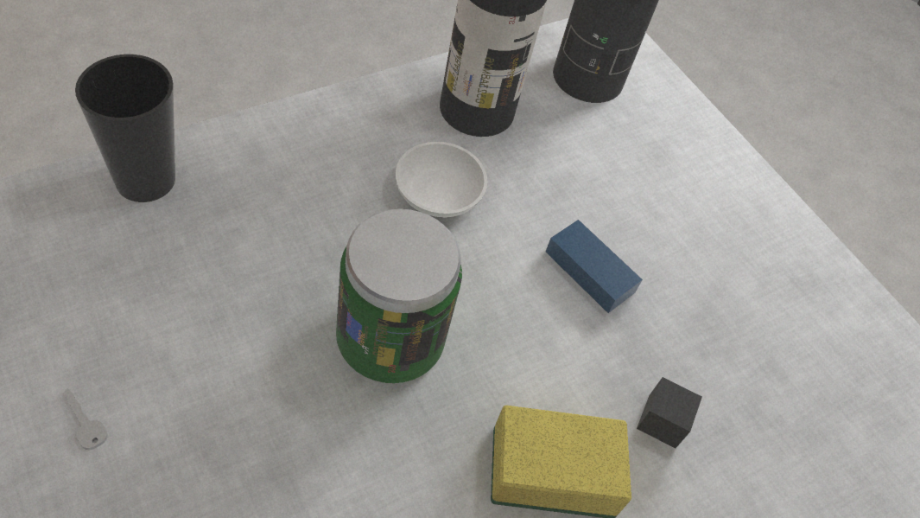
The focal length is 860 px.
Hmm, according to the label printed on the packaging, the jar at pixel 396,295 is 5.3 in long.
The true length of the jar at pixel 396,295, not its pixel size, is 5.3 in.
